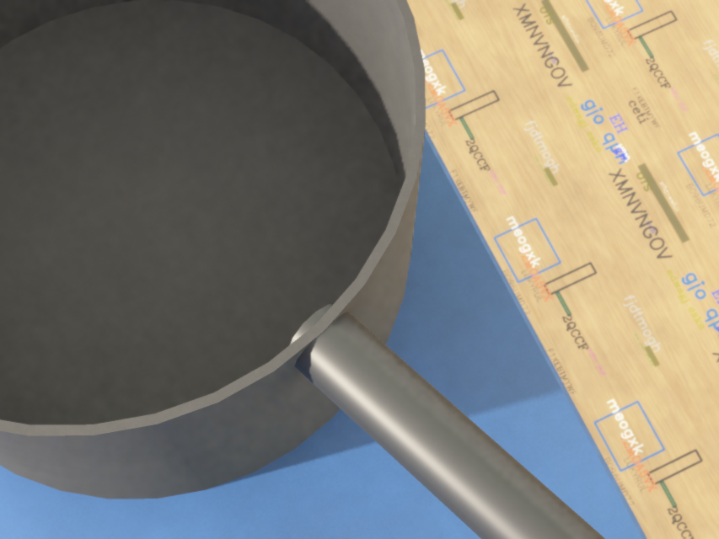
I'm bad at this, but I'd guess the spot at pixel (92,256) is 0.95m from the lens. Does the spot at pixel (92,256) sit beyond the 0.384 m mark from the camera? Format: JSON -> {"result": true}
